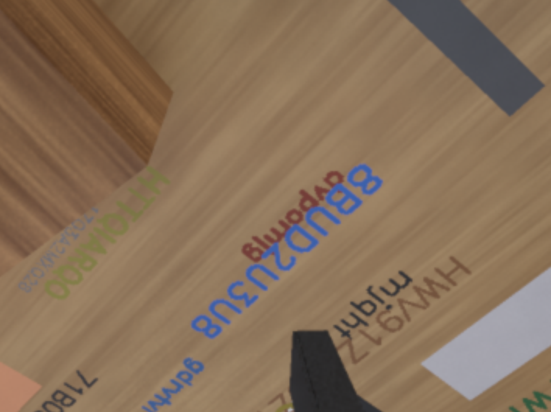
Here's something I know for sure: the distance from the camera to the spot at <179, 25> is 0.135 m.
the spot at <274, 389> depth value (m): 0.203
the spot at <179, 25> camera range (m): 0.135
